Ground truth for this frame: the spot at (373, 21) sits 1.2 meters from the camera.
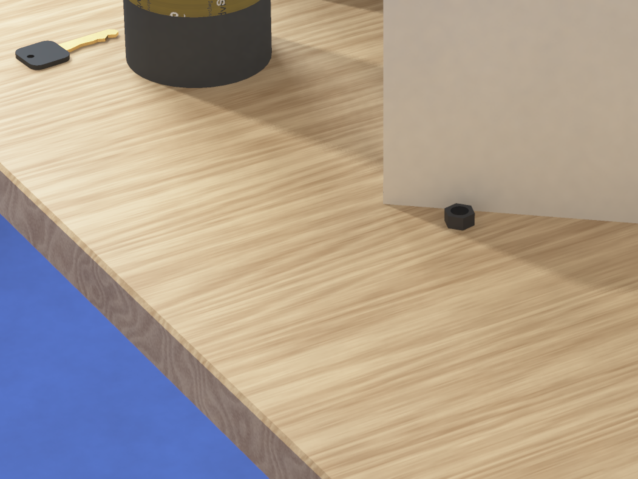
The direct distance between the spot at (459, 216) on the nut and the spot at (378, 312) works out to 0.06 meters.
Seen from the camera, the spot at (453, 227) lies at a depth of 1.05 meters.
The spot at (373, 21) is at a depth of 1.2 meters.
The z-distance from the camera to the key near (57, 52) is 1.17 meters.
